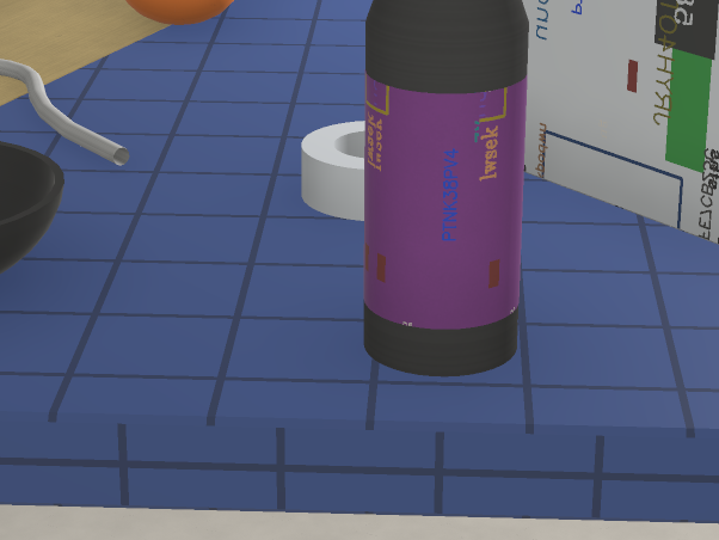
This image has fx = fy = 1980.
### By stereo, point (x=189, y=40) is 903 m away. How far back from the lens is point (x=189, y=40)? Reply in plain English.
It looks closer to 903 mm, so I'd double-check that 903 m.

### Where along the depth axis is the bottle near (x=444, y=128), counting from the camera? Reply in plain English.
The depth is 544 mm.

